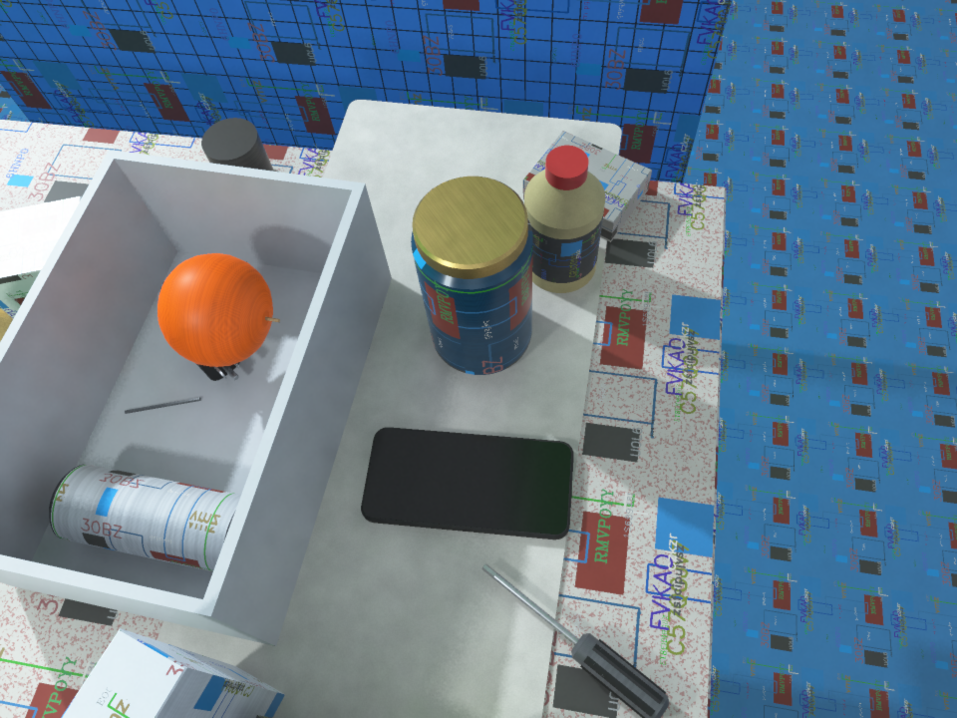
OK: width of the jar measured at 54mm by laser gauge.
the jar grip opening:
54mm
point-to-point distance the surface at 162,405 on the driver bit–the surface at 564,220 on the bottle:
244mm
